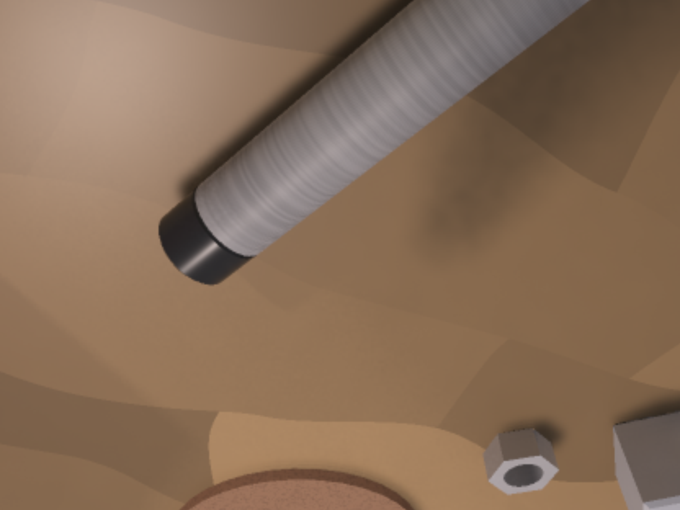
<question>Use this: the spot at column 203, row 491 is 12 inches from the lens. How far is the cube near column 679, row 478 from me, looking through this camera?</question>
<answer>10 inches</answer>
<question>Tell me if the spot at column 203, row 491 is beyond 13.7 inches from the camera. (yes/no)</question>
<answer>no</answer>
